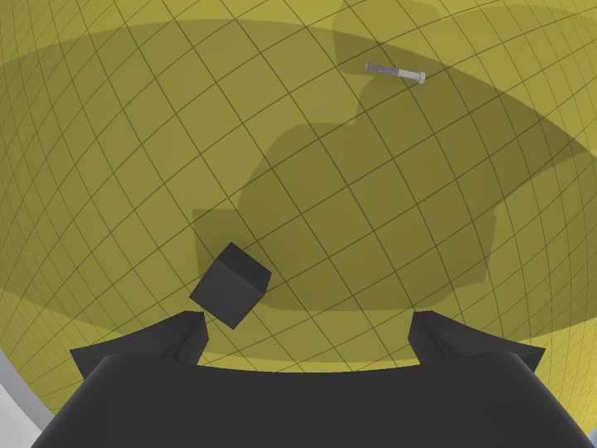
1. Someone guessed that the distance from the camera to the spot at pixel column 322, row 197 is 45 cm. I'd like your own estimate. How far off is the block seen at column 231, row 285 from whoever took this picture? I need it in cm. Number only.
9
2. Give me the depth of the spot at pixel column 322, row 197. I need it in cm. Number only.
10.2
